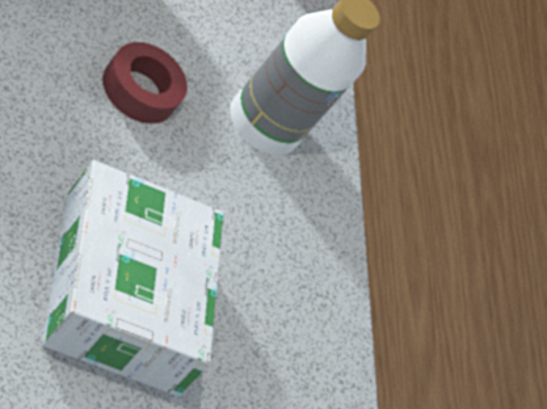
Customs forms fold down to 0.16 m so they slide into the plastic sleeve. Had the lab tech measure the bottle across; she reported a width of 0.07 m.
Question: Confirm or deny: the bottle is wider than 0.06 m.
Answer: yep

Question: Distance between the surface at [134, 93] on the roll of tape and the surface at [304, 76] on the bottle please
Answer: 0.15 m

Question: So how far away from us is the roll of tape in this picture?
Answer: 1.85 m

